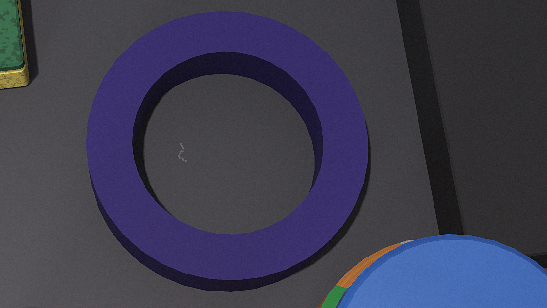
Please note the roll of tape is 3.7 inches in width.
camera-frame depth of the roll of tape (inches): 15.1
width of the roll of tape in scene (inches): 3.7
